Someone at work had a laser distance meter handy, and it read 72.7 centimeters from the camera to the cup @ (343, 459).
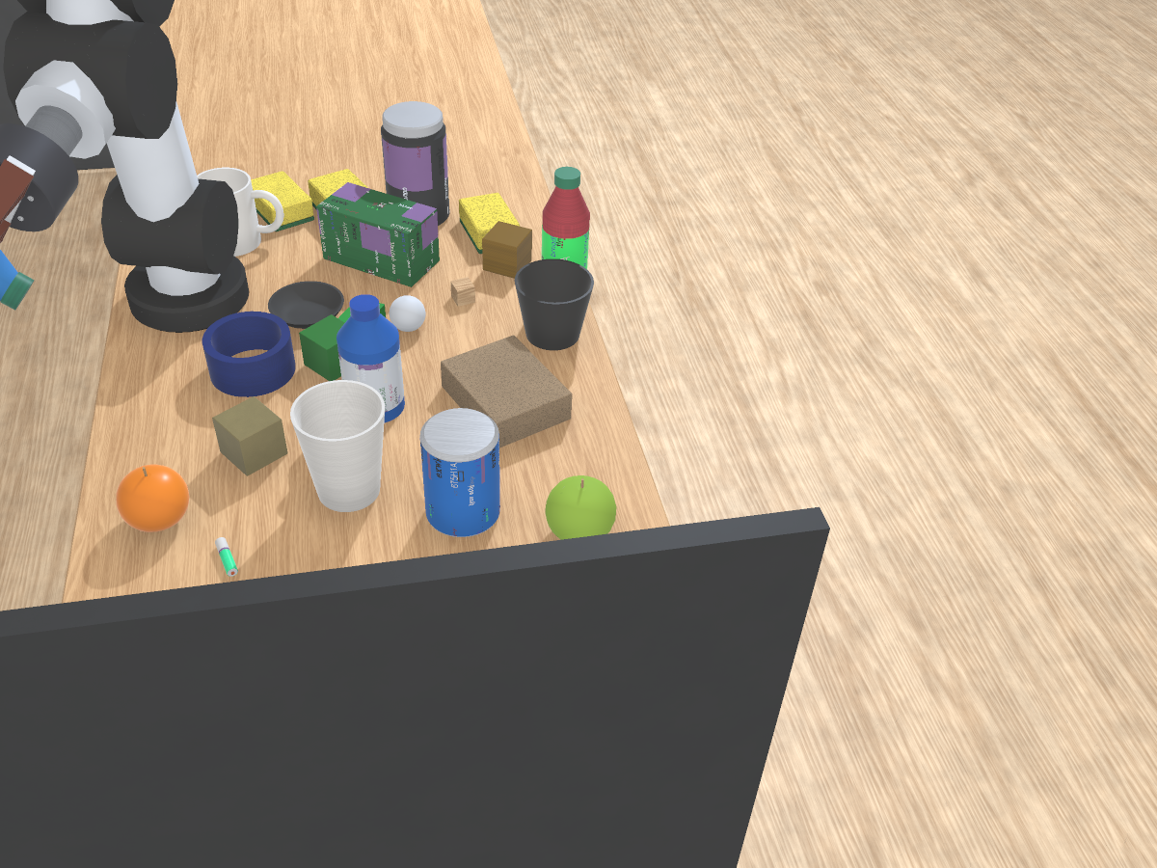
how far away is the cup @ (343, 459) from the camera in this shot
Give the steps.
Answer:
Depth: about 72.7 cm (given)
There's nothing to calculate: the depth is 72.7 cm.
